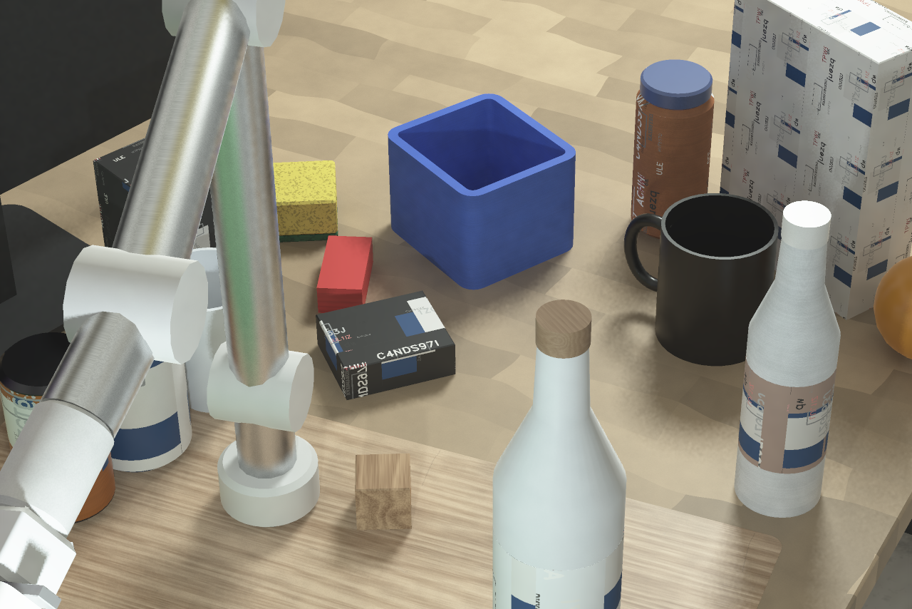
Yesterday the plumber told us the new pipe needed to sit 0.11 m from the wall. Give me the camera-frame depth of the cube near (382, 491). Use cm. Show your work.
Actual size ≈ 3.7 cm
Edges: (355, 492), (410, 491)
Size in pixels = √((410 − 355)² + (492 − 491)²) = 55 px
Focal length ≈ 2090 px
Depth = focal length × actual size / size in pixels = 2090 × 3.7 / 55 = 140.6 cm
